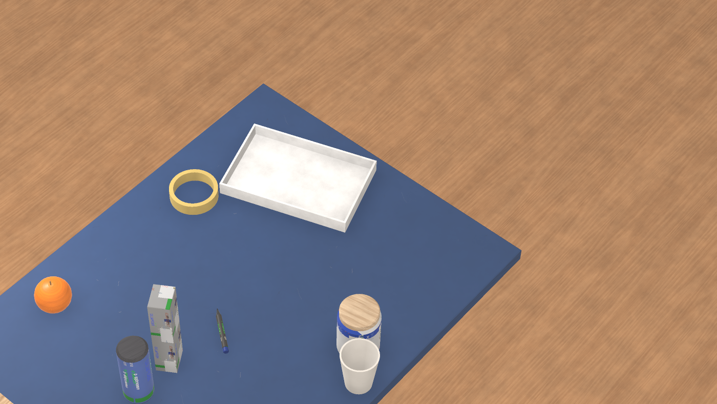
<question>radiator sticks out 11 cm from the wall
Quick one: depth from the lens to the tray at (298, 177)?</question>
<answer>296 cm</answer>
